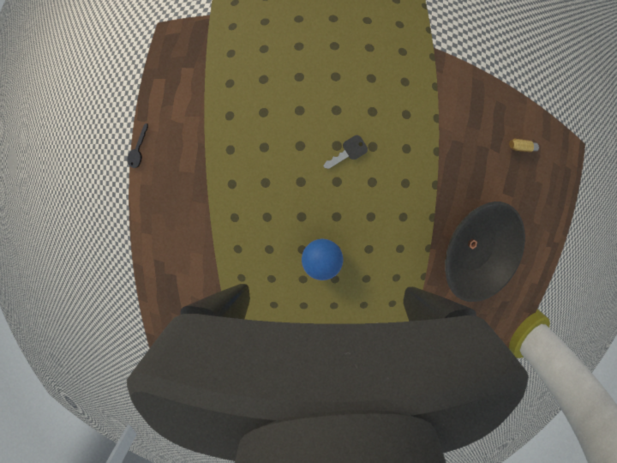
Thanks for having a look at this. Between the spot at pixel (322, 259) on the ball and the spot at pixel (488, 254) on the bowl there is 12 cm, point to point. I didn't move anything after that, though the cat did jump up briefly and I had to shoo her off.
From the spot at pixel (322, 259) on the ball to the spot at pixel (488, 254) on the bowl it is 12 cm.
